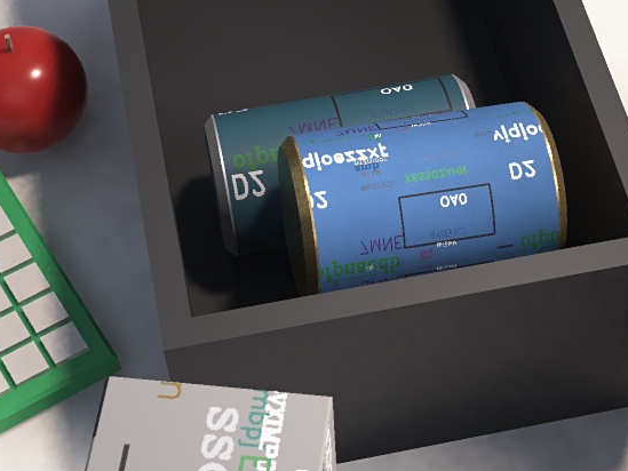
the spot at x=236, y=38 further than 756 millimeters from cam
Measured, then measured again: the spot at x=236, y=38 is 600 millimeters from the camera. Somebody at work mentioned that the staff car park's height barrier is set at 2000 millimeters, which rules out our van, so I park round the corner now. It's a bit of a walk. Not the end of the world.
No.
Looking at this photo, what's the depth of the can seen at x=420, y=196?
461 millimeters.
